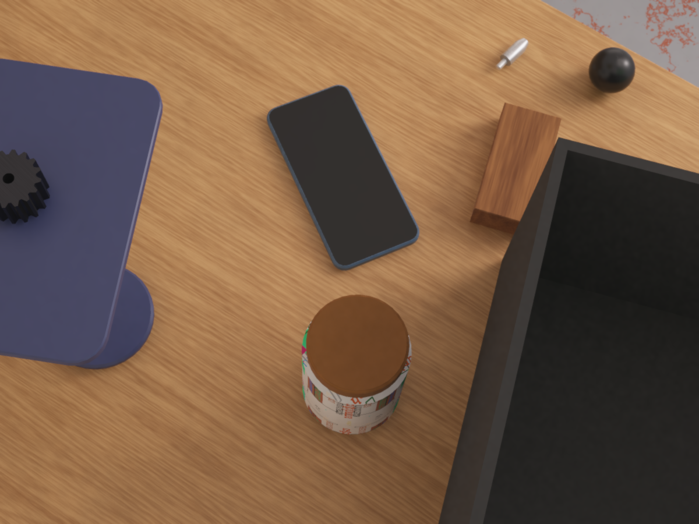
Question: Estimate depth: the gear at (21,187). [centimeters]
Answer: 64.1 cm

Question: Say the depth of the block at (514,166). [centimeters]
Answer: 90.3 cm

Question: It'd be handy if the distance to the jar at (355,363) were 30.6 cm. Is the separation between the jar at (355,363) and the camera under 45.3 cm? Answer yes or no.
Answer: no

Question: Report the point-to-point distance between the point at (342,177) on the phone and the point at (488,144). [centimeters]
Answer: 13.2 cm

